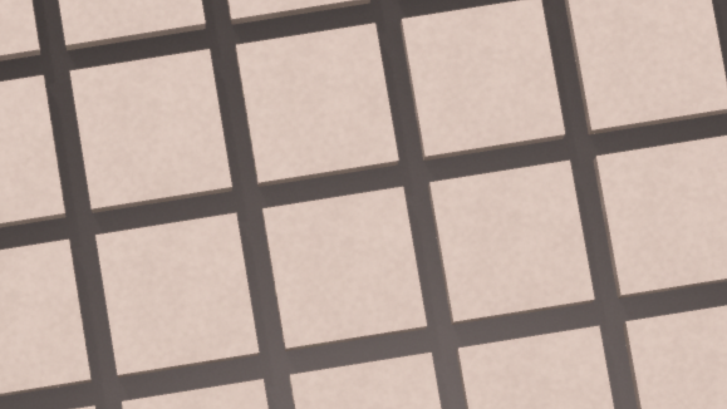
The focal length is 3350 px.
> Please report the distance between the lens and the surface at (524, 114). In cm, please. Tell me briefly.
Around 38 centimeters.
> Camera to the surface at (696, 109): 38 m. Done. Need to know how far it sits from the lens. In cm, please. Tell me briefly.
About 38 centimeters, going by the photo. Is 38 m a typo?
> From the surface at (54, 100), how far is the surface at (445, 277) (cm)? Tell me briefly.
Approximately 5 centimeters.
